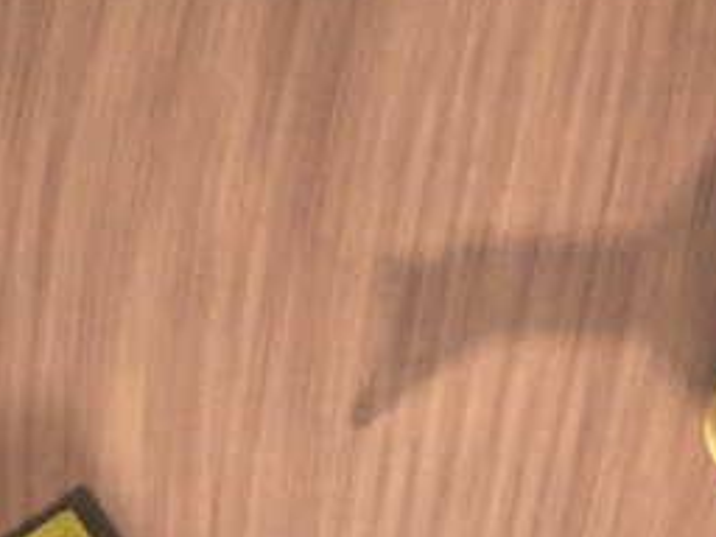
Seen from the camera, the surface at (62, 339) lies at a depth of 23.2 cm.
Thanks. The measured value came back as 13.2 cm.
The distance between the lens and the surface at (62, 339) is 13.2 cm.
